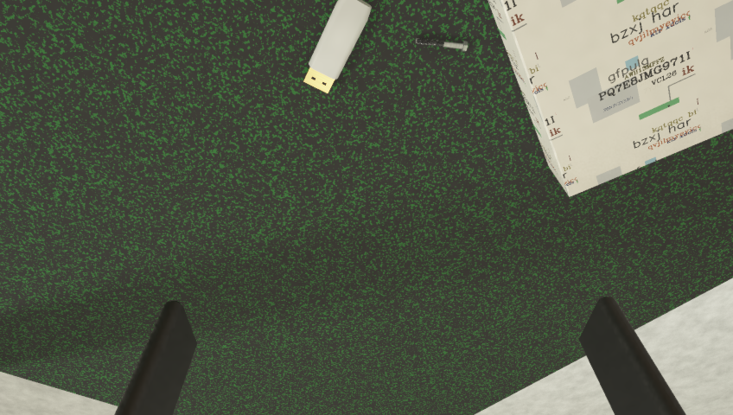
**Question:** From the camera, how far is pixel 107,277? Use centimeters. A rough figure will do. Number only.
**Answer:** 32

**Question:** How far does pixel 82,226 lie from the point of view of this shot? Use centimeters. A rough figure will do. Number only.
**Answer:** 29

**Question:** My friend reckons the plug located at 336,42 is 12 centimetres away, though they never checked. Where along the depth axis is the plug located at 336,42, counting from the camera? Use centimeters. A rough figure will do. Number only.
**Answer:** 21

